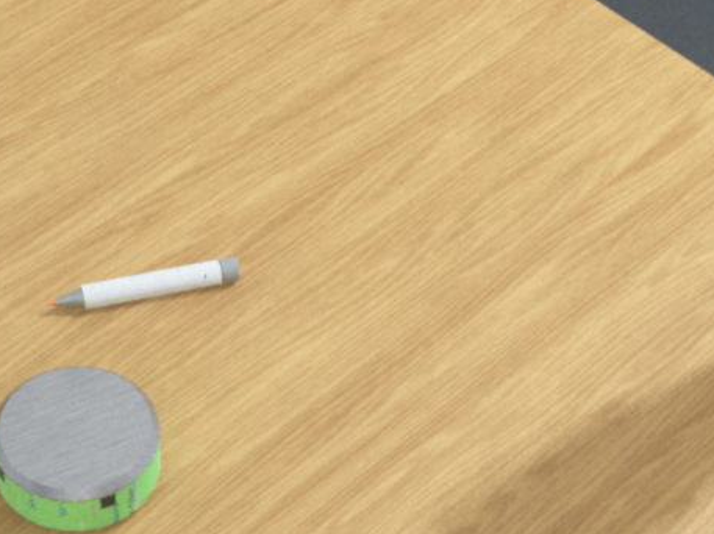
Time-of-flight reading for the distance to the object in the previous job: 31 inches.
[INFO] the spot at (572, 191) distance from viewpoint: 47.7 inches
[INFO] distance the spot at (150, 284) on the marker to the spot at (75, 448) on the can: 5.3 inches
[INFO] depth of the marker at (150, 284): 44.3 inches
